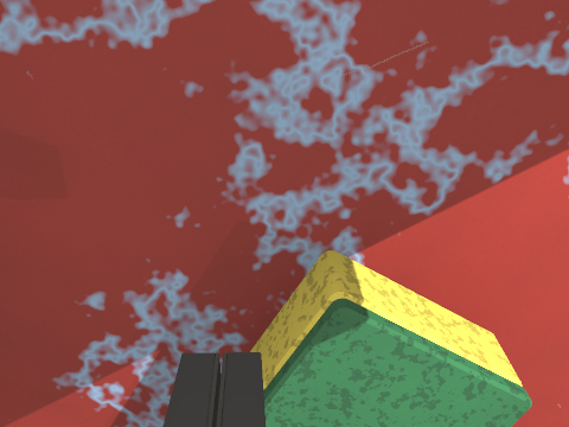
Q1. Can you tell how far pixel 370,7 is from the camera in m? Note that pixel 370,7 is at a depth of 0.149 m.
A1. From what you told me, 0.149 meters.

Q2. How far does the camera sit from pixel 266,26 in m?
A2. The camera is 0.15 meters from pixel 266,26.

